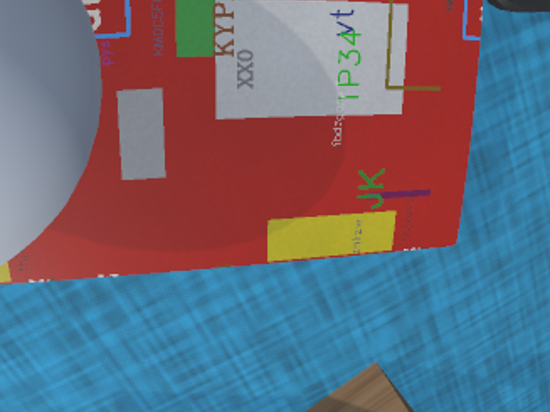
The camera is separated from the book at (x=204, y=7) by 9.5 centimeters.
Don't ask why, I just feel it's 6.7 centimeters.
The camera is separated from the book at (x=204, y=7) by 9.5 centimeters.
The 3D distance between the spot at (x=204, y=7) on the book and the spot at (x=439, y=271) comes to 9.8 centimeters.
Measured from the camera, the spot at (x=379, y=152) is 11.3 centimeters away.
